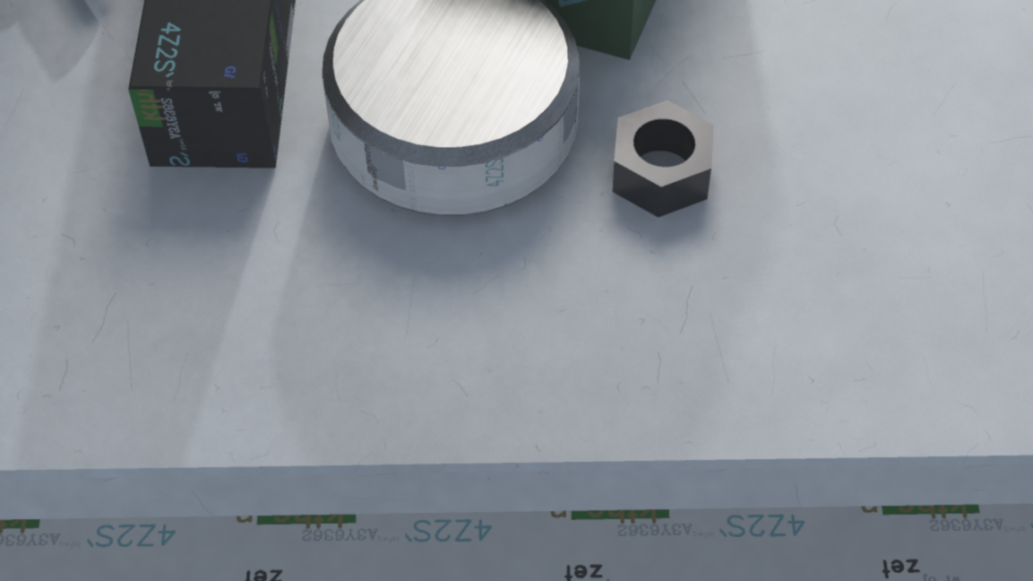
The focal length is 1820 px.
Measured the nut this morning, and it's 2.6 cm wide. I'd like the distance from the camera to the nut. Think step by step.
Actual size = 2.6 cm (given)
Edges: (614, 154), (711, 163)
Size in pixels = √((711 - 614)² + (163 - 154)²) = 97 px
Depth = focal length × actual size / size in pixels = 1820 × 2.6 / 97 = 48.8 cm
